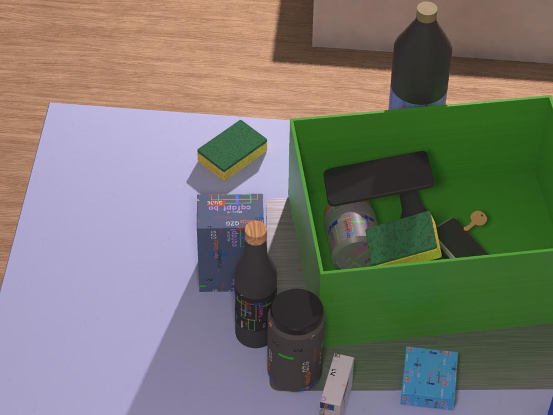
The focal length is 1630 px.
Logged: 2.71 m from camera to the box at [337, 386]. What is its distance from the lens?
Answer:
2.71 m
